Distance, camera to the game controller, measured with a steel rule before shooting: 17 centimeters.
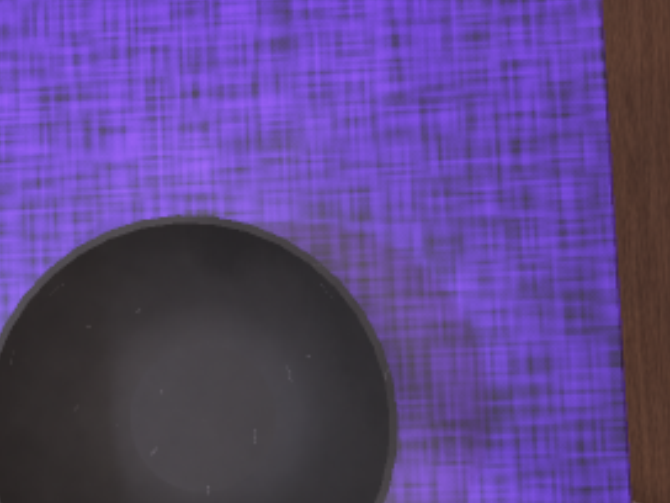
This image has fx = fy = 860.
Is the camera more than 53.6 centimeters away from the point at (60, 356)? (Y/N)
N
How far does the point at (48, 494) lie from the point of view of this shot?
It's 32.7 centimeters away.
